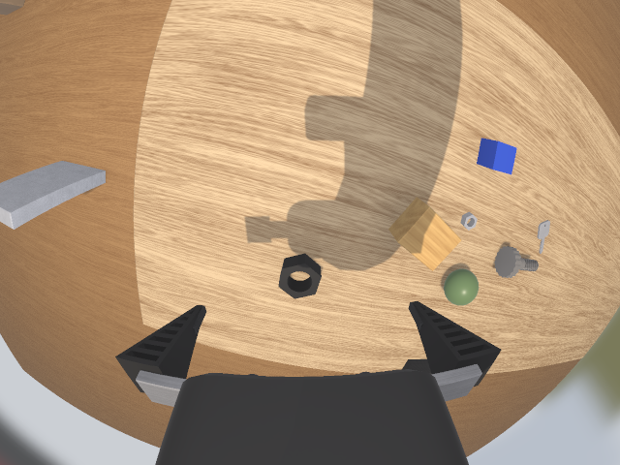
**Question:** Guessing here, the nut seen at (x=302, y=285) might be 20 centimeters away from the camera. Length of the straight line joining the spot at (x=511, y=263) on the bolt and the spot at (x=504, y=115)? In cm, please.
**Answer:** 16.7

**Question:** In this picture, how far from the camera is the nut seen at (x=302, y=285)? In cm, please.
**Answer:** 26.8

